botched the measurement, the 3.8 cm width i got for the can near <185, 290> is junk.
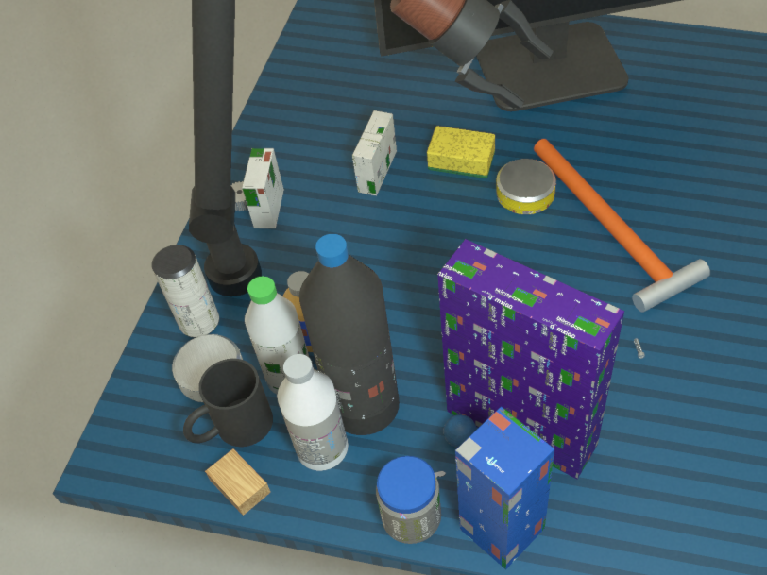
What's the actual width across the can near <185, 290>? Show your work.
Depth: about 118.4 cm
Edge pixels: (166, 299), (205, 282)
Span in pixels = sqrt((205 - 166)^2 + (299 - 282)^2) = 43 px
Focal length: about 950 px
True span = depth * span in pixels / focal length = 118.4 * 43 / 950 = 5.4 cm
